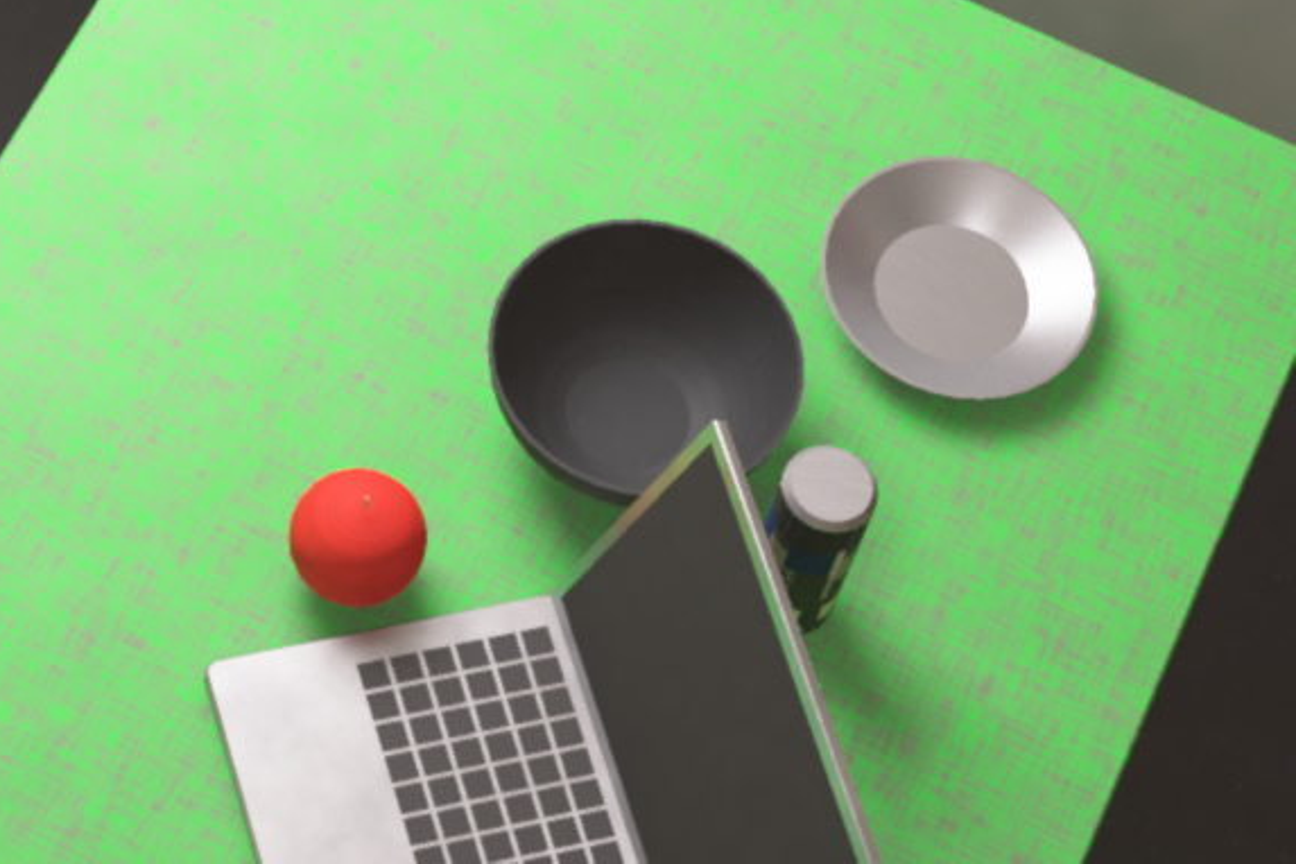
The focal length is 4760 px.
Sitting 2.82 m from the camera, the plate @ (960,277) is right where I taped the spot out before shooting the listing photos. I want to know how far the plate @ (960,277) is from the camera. 2.82 m
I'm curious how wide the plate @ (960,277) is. about 0.16 m
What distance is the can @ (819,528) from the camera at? about 2.57 m
